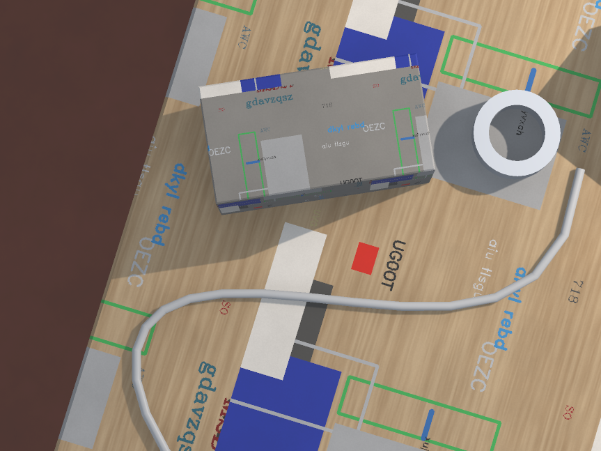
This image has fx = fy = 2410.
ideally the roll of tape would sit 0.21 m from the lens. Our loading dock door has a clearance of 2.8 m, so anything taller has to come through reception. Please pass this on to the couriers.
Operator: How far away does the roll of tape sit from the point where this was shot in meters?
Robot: 1.37 m, roughly.
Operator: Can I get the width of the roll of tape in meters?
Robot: Somewhere near 0.05 m.
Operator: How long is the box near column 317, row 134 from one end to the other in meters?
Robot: Looks like 0.12 m.
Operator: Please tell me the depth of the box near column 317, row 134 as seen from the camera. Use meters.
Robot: I'd say 1.3 m.
